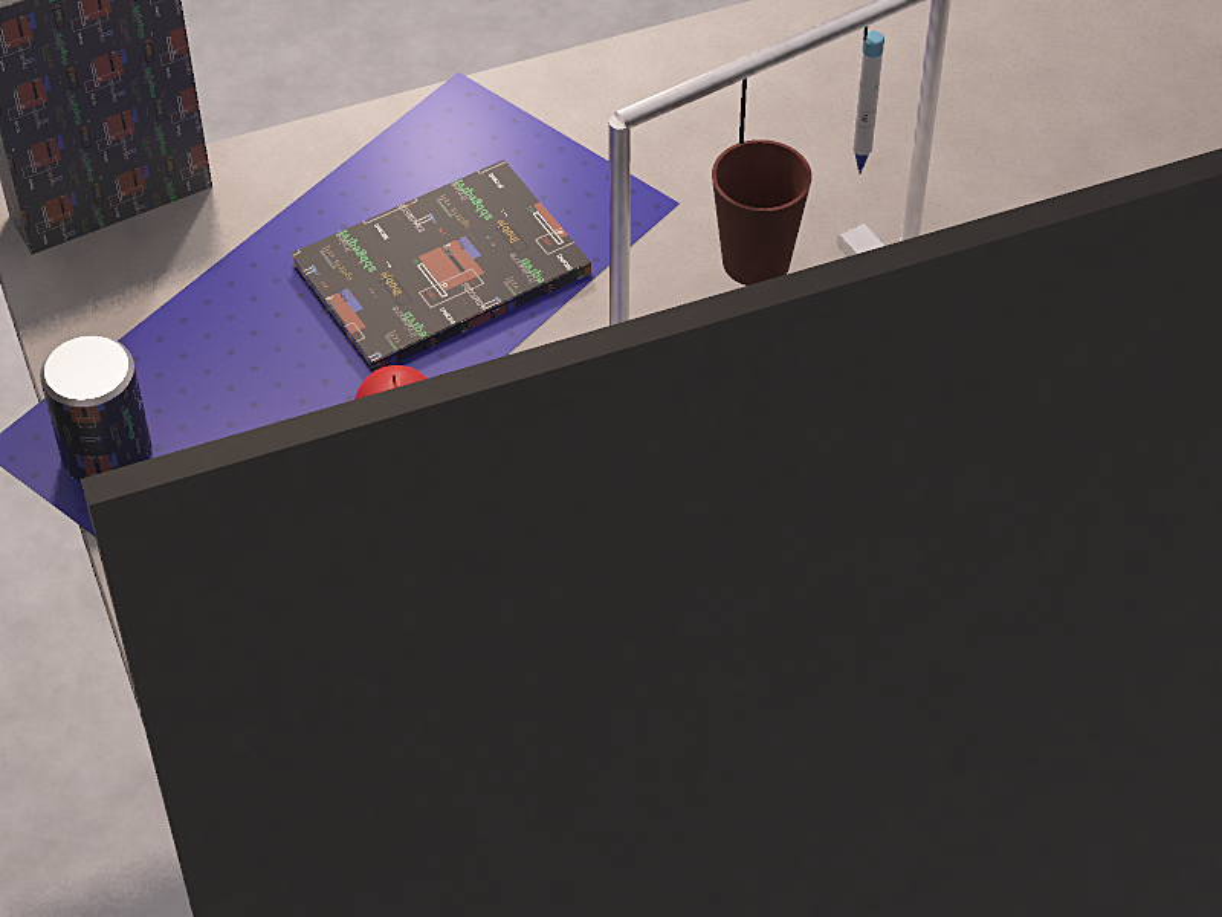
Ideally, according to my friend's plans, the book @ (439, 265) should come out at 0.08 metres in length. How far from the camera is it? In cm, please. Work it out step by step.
Real span ≈ 21.8 cm
Endpoints: (329, 314), (549, 214)
Apparent span = √((549 − 329)² + (314 − 214)²) = 242 px
Focal length ≈ 2610 px
Distance from the camera = focal length × real span ÷ apparent span = 2610 × 21.8 ÷ 242 = 235.1 cm
